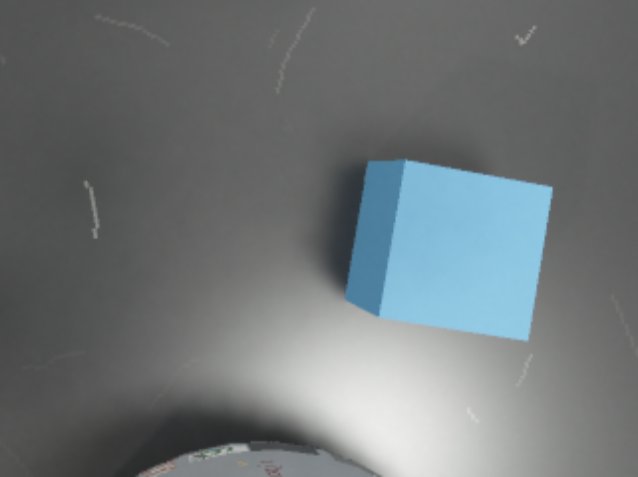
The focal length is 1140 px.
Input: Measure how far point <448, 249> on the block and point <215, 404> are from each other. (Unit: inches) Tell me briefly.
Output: About 2 in.
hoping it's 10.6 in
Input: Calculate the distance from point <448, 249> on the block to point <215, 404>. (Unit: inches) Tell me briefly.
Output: Roughly 2 in in a straight line.
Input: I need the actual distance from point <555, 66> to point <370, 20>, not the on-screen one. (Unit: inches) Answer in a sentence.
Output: They're about 1.4 in apart.
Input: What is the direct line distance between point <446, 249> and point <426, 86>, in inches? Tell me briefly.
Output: Estimated: 1.5 in.
